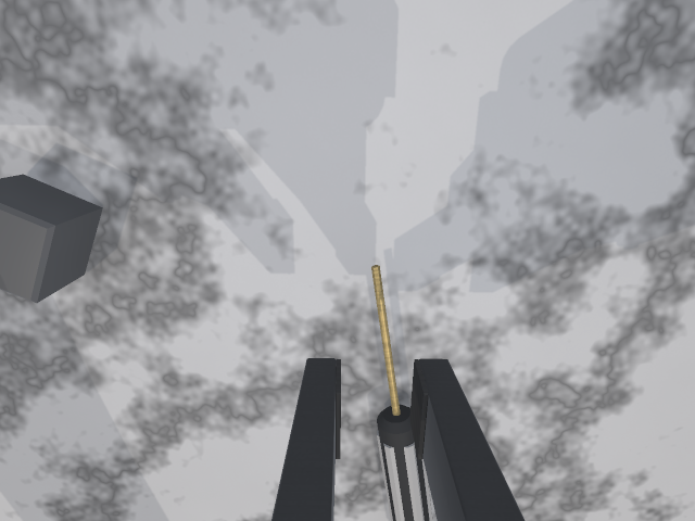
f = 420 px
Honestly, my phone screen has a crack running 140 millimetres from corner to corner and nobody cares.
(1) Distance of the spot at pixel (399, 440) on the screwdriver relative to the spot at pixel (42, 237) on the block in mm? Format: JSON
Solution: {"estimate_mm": 148}
